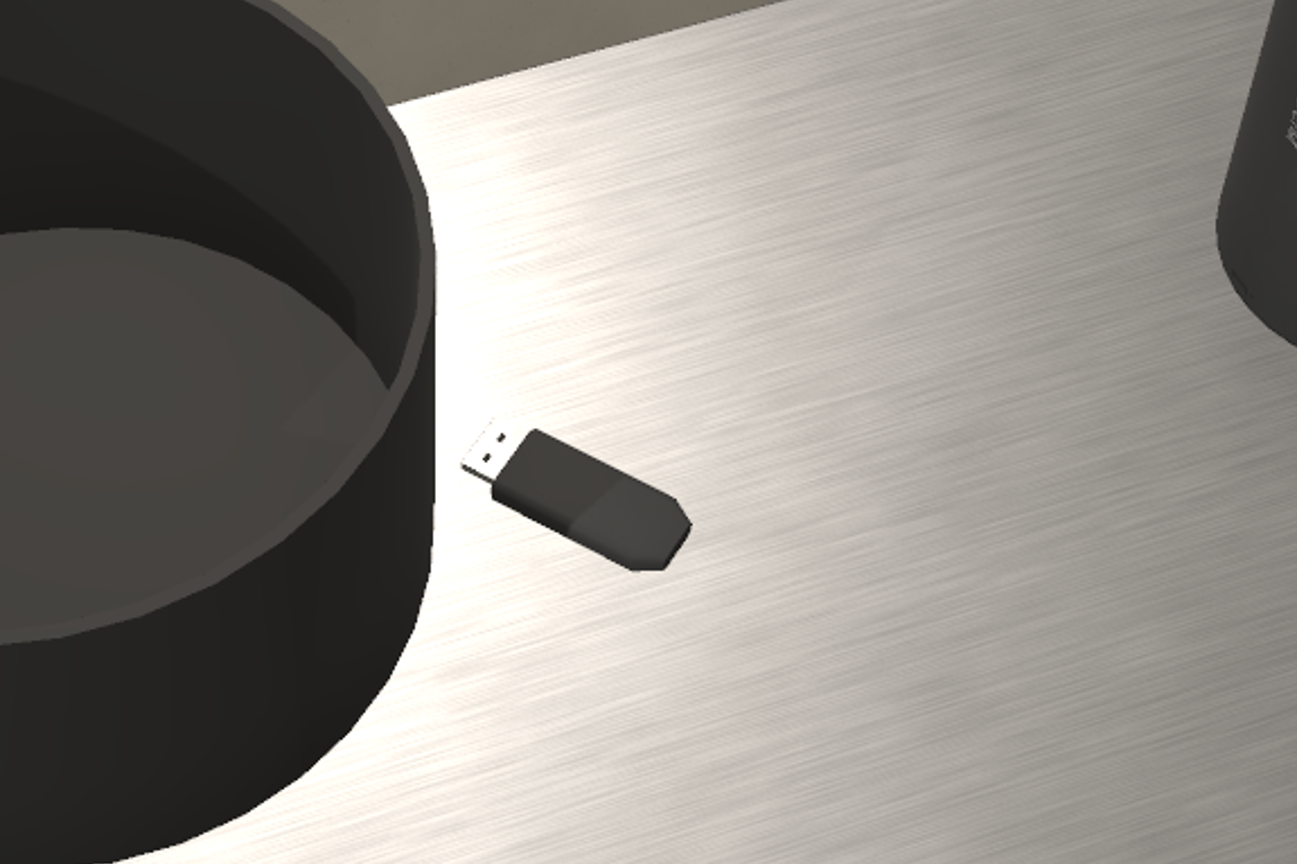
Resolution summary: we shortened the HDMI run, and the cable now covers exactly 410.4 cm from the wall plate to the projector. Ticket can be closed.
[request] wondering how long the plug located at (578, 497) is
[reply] close to 5.1 cm
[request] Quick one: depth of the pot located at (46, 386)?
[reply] The pot located at (46, 386) sits about 74.6 cm away.
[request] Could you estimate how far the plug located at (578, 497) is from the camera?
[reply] It's about 72.8 cm away.
